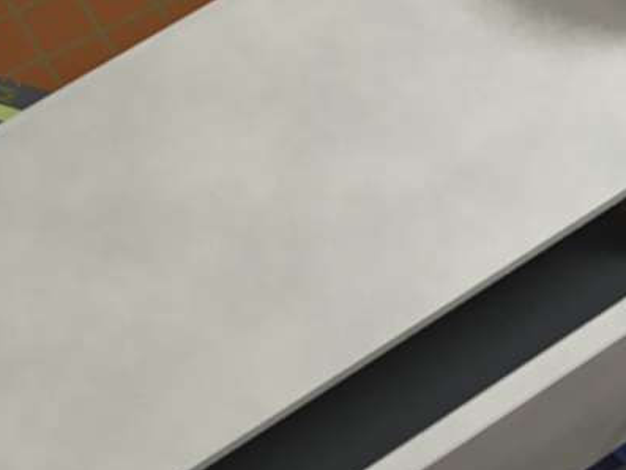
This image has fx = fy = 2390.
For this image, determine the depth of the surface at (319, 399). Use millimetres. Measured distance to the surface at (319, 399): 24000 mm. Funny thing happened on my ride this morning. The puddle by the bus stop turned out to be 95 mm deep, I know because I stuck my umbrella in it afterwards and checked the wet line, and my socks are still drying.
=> I think there's been a mix-up: it looks like 1019 mm, not 24000 mm.
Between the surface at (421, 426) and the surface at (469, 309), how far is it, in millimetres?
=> 60 mm
